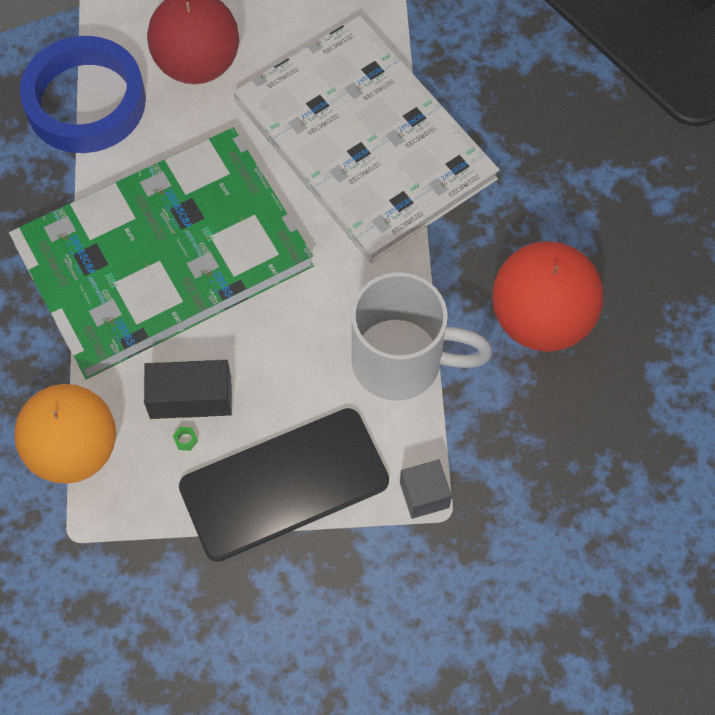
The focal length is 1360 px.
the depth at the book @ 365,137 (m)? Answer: It's about 1.126 m away.
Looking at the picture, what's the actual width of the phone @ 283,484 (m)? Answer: 0.072 m
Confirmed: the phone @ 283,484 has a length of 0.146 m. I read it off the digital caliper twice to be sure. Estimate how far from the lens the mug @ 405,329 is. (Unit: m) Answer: It's 1.065 m away.
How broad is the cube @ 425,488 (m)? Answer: 0.033 m
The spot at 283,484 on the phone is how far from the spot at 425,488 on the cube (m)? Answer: It comes to 0.107 m.
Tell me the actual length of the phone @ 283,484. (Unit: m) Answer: 0.146 m.
